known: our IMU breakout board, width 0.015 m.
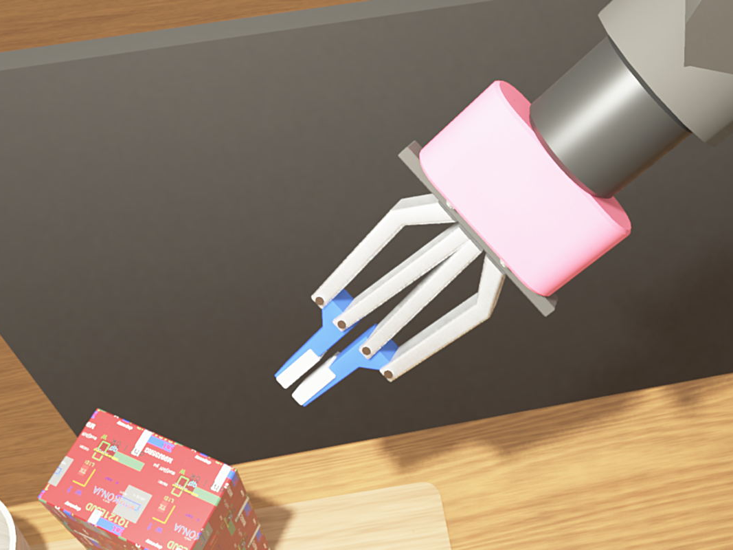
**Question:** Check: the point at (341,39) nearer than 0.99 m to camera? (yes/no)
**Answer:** Yes.

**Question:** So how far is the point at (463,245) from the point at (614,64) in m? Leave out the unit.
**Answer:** 0.1

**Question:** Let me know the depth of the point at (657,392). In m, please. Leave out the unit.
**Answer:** 0.7

